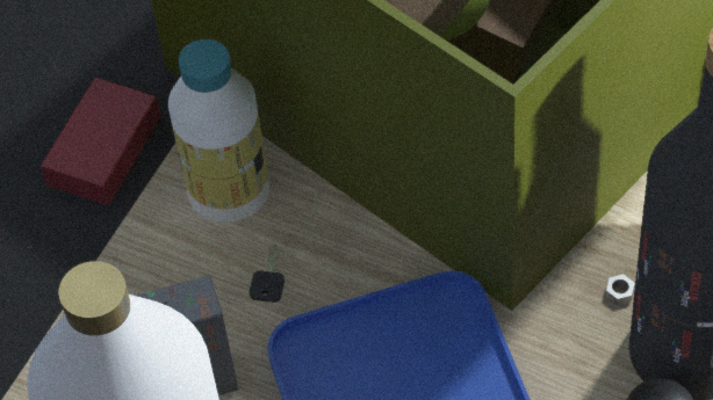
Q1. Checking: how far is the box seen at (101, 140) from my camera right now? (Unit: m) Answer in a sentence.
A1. It's about 1.34 m away.

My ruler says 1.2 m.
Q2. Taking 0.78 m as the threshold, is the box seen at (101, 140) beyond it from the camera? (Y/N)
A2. Y.

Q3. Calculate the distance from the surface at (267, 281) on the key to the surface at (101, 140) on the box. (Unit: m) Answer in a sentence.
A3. It comes to 0.13 m.

